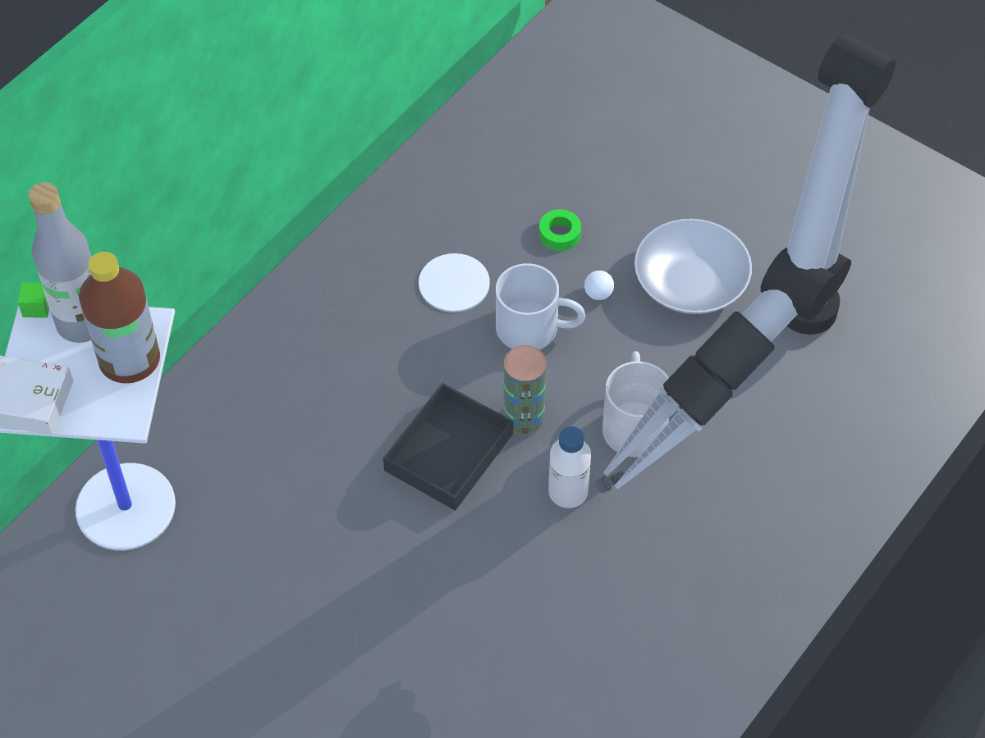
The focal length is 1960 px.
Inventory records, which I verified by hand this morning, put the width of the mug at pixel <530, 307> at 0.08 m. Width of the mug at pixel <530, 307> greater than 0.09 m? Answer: no
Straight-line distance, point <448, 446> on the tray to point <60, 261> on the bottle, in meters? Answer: about 0.51 m
